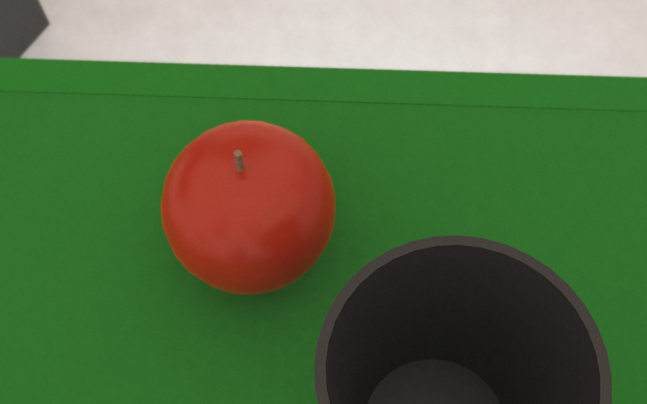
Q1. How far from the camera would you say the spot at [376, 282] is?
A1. About 9.8 in.

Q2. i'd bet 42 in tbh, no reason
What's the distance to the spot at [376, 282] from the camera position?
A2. About 9.8 in.

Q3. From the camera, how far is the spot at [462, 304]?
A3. About 10.8 in.

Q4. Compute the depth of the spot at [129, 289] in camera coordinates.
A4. About 12.8 in.

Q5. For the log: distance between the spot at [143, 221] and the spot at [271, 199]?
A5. About 3.1 in.

